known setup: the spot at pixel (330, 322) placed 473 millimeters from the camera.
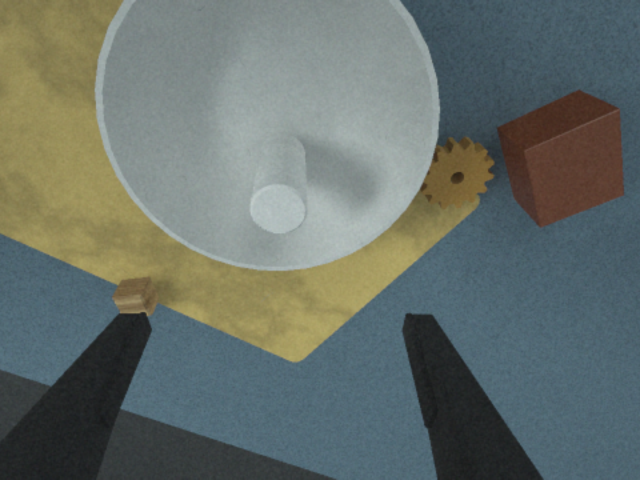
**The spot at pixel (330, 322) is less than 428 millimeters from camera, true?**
no

